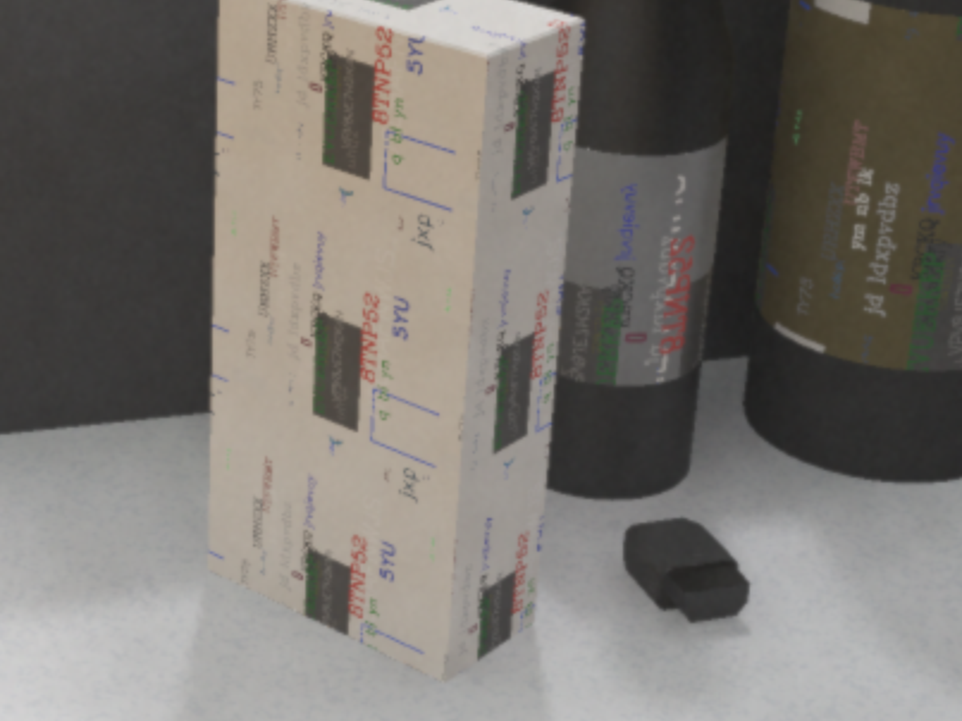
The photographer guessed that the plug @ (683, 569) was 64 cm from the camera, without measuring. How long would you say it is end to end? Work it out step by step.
Distance from the camera ≈ 68.0 cm
Edge pixels: (637, 523), (728, 614)
Span in the image = √((728 - 637)² + (614 - 523)²) = 129 px
Focal length ≈ 2360 px
Physical span = distance from the camera × span in the image / focal length = 68.0 × 129 / 2360 = 3.7 cm
